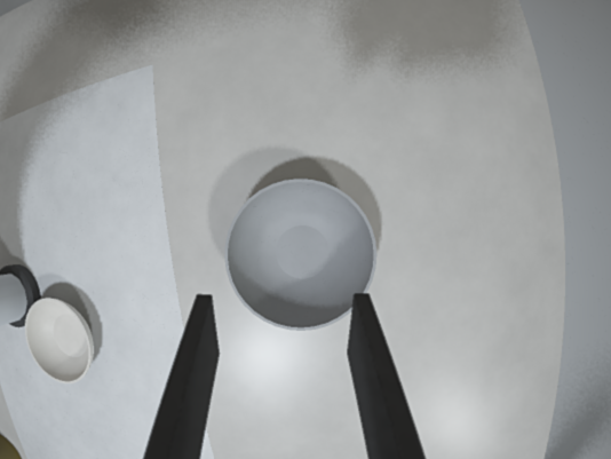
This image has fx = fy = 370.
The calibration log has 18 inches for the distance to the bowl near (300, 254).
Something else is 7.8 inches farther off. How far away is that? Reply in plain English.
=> That would be 25.8 inches.
